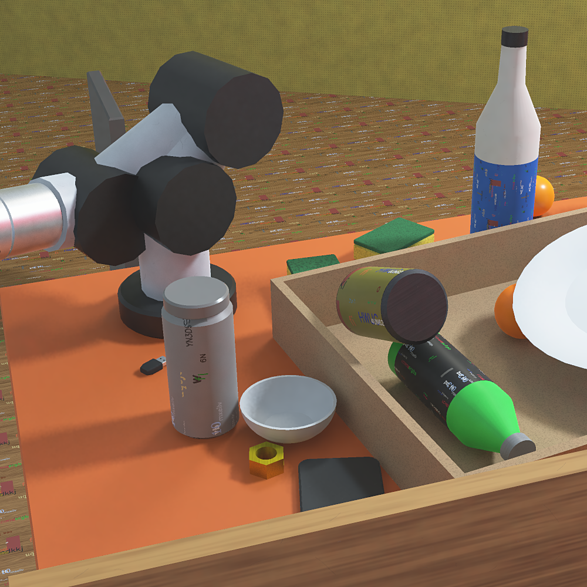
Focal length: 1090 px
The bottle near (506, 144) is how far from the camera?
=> Looks like 127.4 centimeters.
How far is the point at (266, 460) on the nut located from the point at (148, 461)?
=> It comes to 11.9 centimeters.
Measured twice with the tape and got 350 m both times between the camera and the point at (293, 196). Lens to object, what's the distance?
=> About 347.4 centimeters, going by the photo. Is 350 m a typo?
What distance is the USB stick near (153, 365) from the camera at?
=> Depth: 118.3 centimeters.
